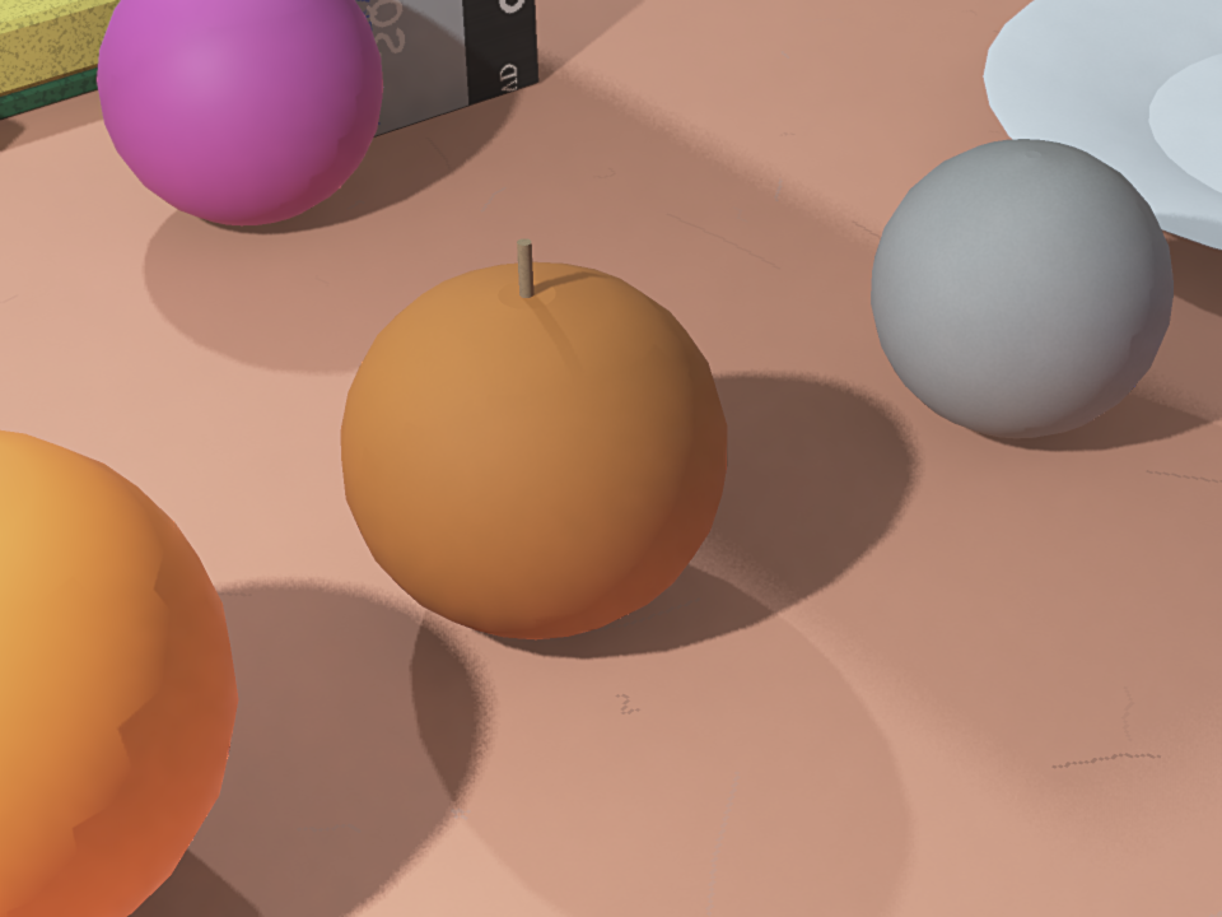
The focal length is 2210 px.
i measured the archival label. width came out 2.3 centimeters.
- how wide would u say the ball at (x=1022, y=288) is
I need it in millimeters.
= 58
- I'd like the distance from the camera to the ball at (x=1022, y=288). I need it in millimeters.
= 414
